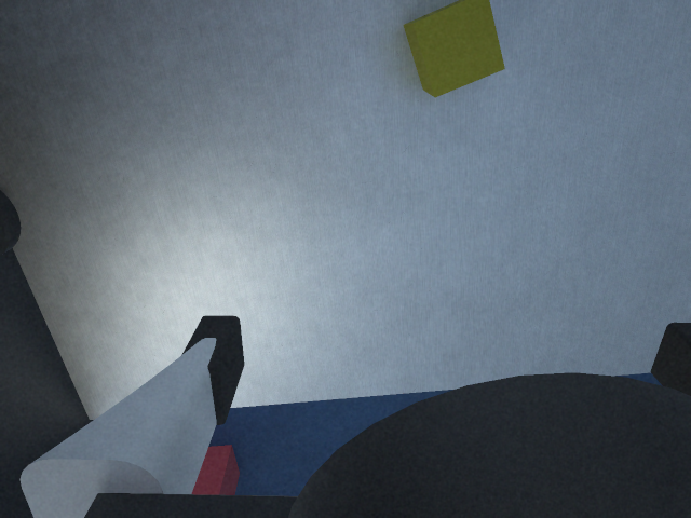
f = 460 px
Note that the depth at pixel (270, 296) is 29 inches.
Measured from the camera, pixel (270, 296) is 29 inches away.
